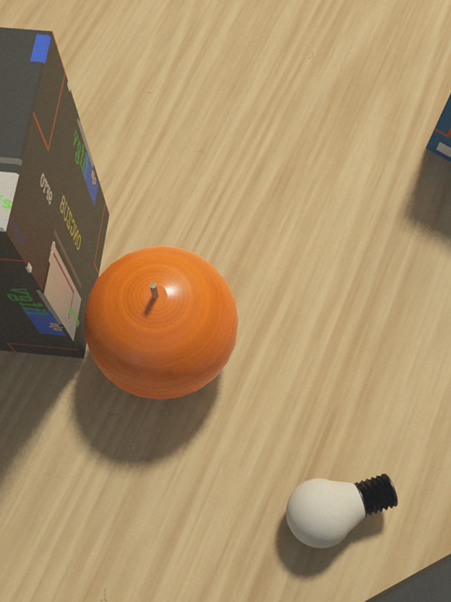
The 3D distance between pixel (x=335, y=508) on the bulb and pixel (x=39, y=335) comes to 13.6 cm.
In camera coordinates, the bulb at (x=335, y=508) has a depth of 26.8 cm.
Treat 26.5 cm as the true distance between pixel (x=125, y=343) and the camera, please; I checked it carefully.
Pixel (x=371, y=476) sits 29.8 cm from the camera.
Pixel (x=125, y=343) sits 26.5 cm from the camera.
